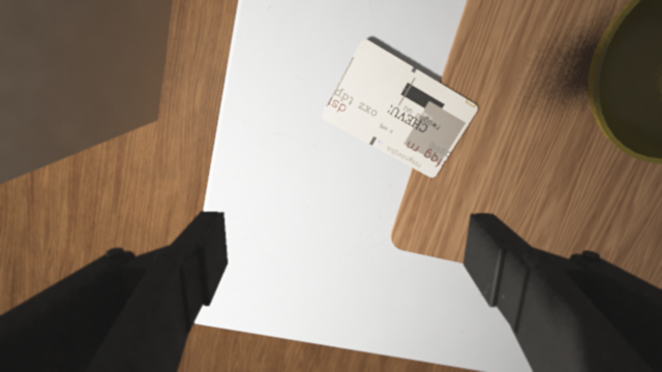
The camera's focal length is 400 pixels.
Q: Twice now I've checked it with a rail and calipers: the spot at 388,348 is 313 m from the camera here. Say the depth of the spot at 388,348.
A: I think there's been a mix-up: it looks like 313 mm, not 313 m.
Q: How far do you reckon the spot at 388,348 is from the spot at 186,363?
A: 1005 mm.
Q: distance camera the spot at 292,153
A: 262 mm.
